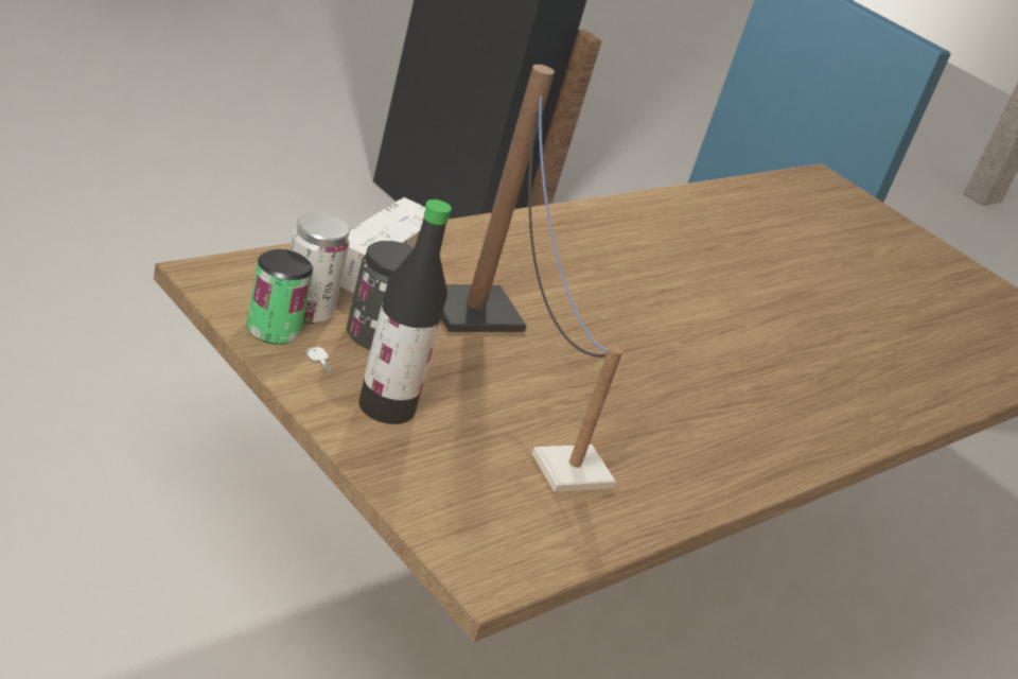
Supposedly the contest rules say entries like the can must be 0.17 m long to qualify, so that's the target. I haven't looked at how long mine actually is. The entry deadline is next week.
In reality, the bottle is 0.07 m wide.
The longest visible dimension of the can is 0.13 m.
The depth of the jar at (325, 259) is 1.8 m.
